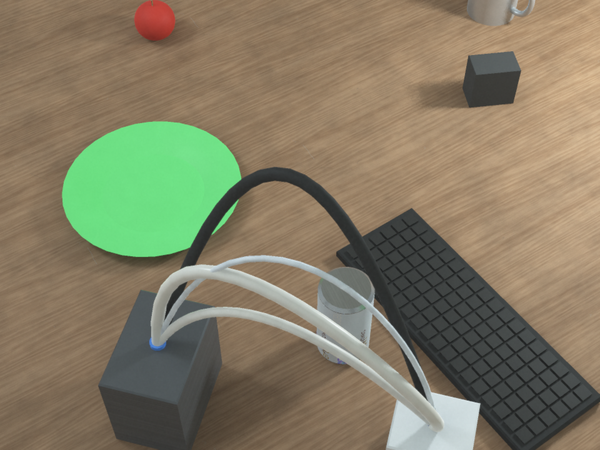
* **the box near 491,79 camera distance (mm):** 1406
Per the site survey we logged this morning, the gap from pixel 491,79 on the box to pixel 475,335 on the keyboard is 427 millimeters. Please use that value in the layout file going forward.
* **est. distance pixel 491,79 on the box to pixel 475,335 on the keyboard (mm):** 427
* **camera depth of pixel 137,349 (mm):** 1033
